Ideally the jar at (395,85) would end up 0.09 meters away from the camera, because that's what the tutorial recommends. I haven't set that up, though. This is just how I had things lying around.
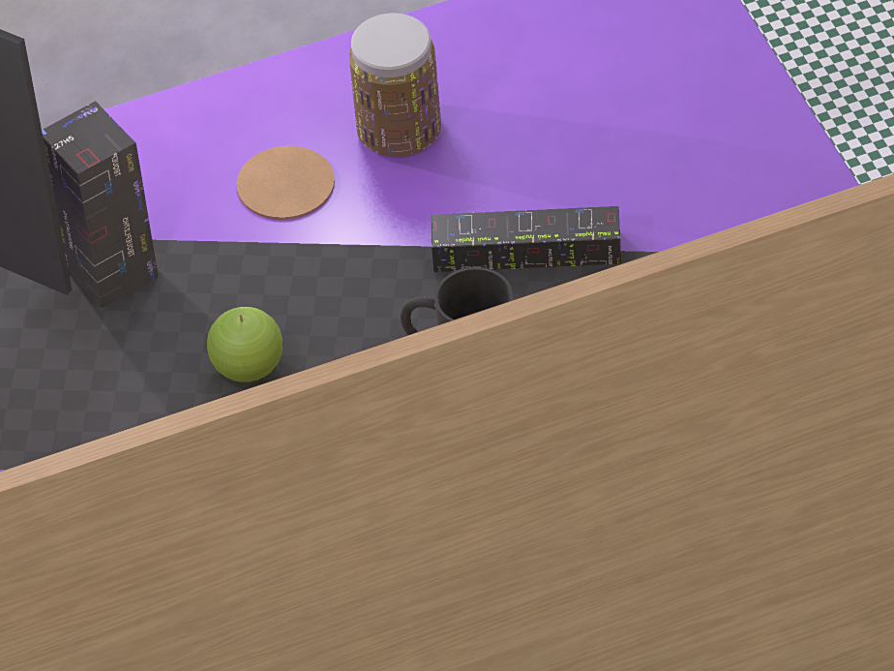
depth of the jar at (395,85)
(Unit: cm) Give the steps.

Real size ≈ 8.5 cm
Edge pixels: (352, 88), (437, 81)
Size in pixels = √((437 - 352)² + (88 - 81)²) = 85 px
Focal length ≈ 4120 px
Depth = focal length · real size / size in pixels = 4120 · 8.5 / 85 = 412.0 cm
